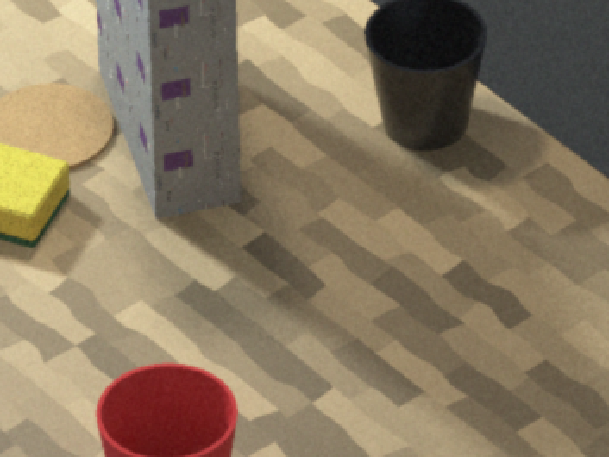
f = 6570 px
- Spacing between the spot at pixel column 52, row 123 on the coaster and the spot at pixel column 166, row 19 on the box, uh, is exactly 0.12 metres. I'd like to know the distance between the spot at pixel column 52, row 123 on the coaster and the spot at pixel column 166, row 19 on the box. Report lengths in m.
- 0.12 metres.
